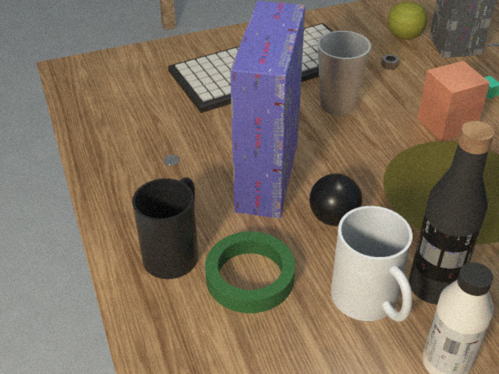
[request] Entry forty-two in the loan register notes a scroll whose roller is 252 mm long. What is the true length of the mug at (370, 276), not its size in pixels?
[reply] 129 mm
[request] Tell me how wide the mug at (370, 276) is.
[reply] 76 mm
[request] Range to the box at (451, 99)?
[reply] 951 mm
